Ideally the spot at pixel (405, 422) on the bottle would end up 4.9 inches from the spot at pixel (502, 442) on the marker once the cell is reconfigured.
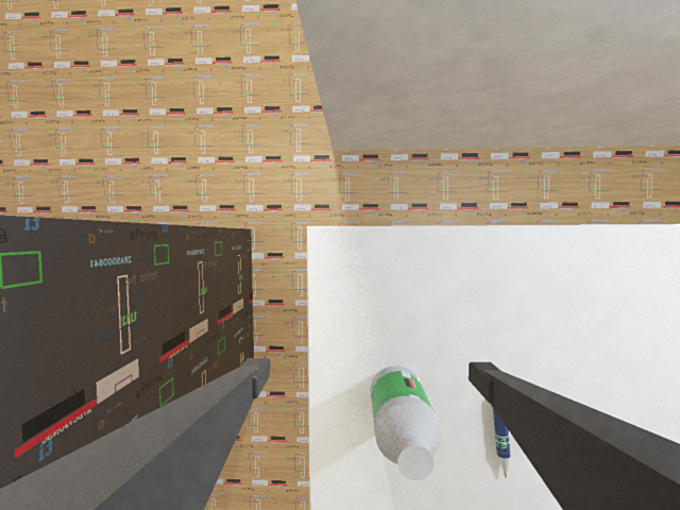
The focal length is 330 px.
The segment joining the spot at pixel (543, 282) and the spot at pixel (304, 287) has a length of 31.2 inches.
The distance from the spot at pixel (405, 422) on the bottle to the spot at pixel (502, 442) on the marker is 6.7 inches.
